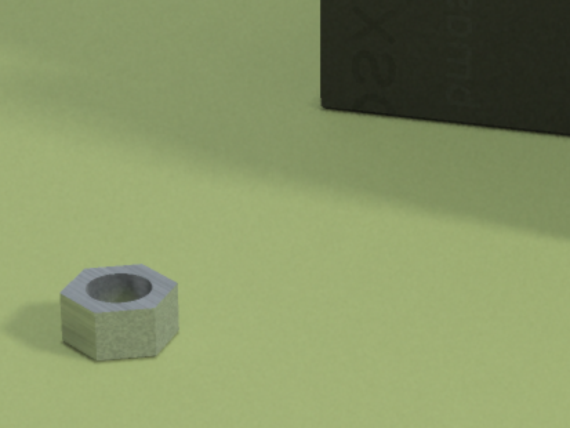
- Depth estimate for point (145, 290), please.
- Roughly 41.9 centimetres
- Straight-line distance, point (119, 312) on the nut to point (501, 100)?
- Roughly 11.1 centimetres
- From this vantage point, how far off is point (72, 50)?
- Roughly 53.4 centimetres
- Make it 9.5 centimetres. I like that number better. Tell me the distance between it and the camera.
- Roughly 53.4 centimetres
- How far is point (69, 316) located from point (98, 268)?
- Roughly 1.2 centimetres
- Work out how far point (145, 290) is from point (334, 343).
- Roughly 3.1 centimetres
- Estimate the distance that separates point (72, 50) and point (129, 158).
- Roughly 5.7 centimetres
